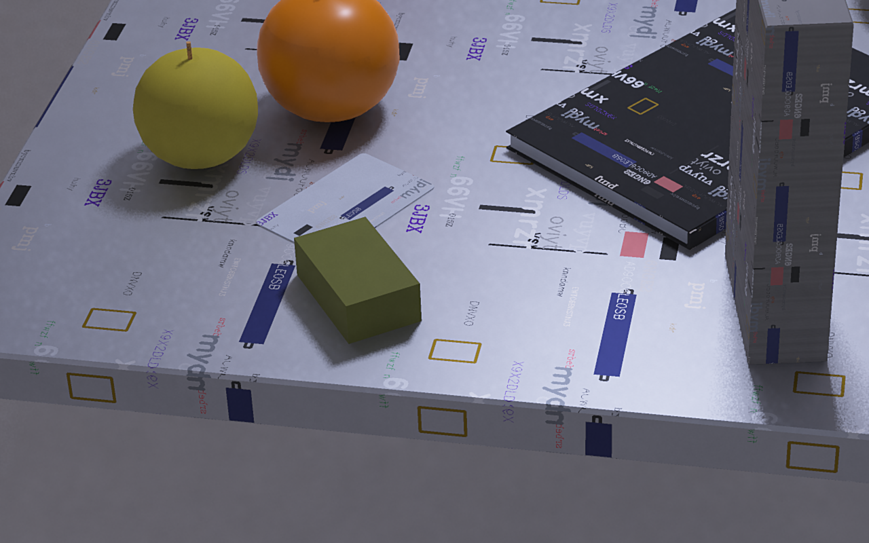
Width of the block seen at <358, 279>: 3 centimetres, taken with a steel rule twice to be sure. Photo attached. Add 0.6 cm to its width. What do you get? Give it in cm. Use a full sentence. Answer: It works out to 3.6 cm.
